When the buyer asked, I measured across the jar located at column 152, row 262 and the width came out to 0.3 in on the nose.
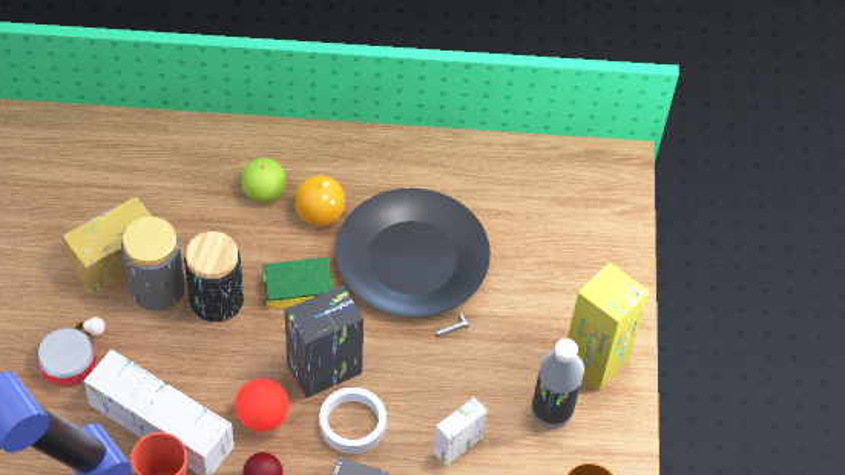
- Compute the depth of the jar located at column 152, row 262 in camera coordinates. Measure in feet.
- 8.1 ft.
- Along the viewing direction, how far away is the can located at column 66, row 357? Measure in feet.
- 8.2 ft.
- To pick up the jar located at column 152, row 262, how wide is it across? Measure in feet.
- Roughly 0.3 ft. The 0.3 in figure must have the wrong number or unit.
